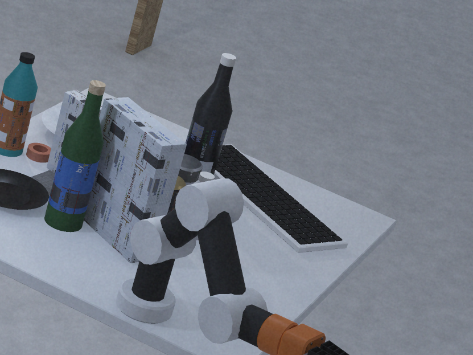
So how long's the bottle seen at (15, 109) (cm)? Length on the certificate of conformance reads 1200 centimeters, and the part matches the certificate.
That 1200 centimeters doesn't fit this picture. I'd estimate 23 centimeters.

